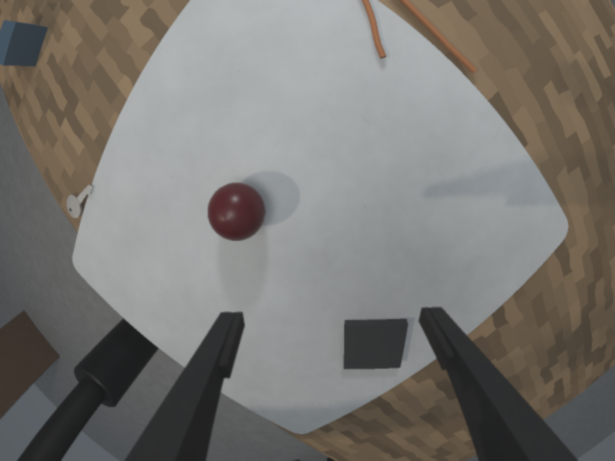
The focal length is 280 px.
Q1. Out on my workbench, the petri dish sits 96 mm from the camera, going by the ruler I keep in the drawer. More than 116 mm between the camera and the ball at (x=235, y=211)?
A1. yes

